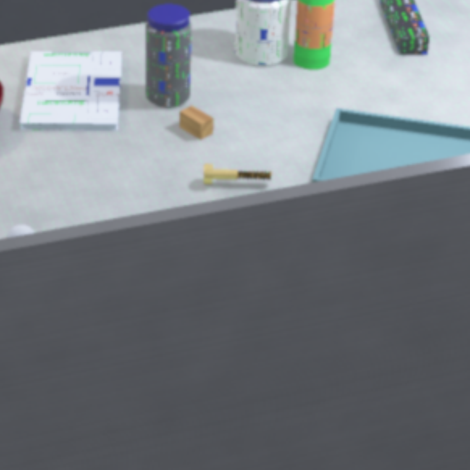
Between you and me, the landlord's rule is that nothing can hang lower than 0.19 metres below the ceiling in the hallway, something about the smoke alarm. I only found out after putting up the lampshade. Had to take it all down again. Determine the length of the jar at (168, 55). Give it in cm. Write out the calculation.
Depth ~ 228.5 cm
Edge pixels: (168, 5), (168, 107)
Size in the image = 107 - 5 = 102 px
Focal length ~ 1490 px
True size = depth * size in the image / focal length = 228.5 * 102 / 1490 = 15.6 cm
